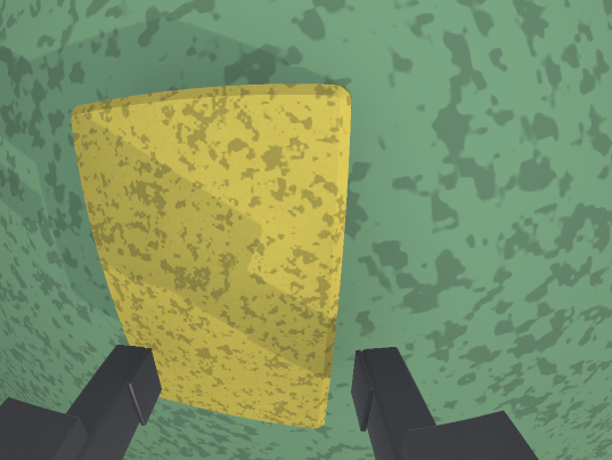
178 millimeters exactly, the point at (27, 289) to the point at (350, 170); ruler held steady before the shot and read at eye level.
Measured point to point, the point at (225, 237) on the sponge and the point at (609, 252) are 127 millimeters apart.
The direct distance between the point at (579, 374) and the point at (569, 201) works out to 94 millimeters.
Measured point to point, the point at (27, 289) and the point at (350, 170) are 178 millimeters apart.
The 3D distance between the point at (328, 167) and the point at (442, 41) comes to 47 millimeters.
